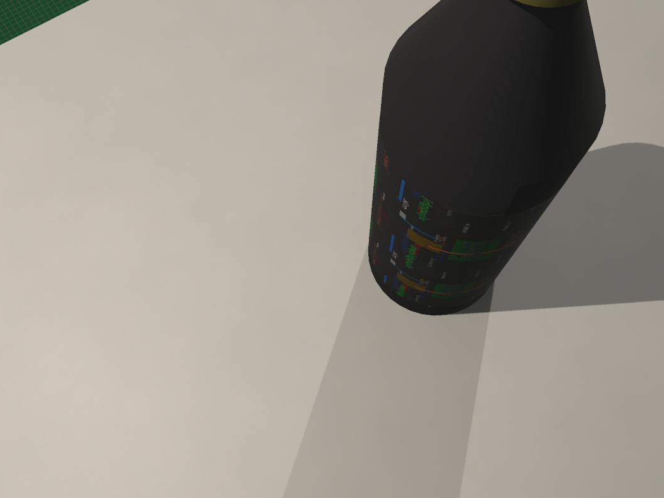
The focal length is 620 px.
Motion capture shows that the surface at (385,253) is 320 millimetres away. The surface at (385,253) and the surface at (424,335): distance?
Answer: 71 millimetres
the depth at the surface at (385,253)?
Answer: 320 millimetres
